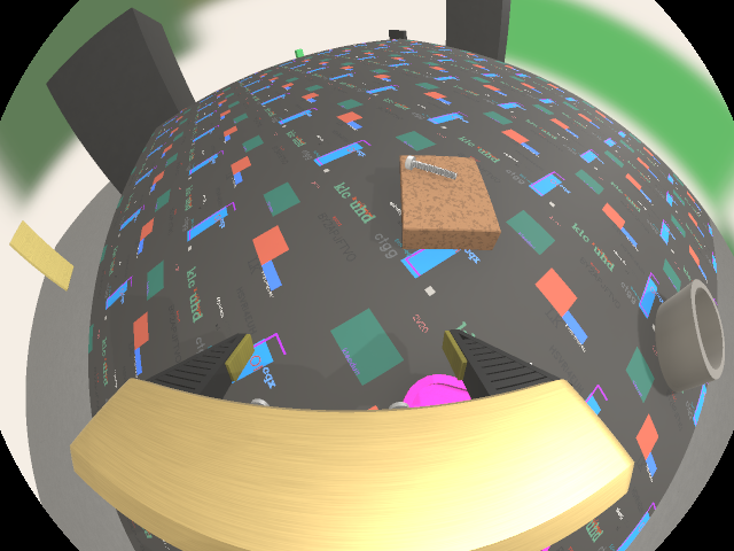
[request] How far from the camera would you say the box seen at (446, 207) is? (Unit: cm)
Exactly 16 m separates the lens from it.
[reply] About 15.9 cm, going by the photo. Is 16 m a typo?
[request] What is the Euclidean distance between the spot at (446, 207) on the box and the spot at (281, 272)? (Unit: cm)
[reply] 12.6 cm
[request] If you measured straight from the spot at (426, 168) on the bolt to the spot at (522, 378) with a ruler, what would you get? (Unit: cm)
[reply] 15.5 cm
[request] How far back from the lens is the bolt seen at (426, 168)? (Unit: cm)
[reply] 17.2 cm
